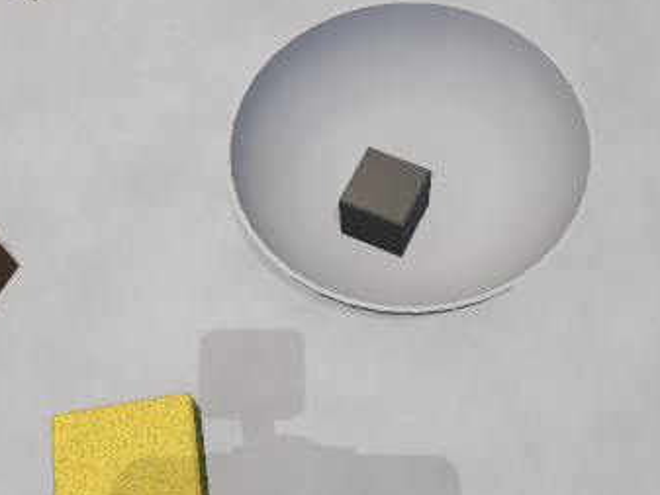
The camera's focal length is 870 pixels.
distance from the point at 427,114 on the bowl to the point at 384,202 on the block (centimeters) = 9.4
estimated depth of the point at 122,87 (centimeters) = 56.4
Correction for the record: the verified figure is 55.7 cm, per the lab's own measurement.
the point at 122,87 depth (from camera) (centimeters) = 55.7
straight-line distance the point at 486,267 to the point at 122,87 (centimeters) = 25.7
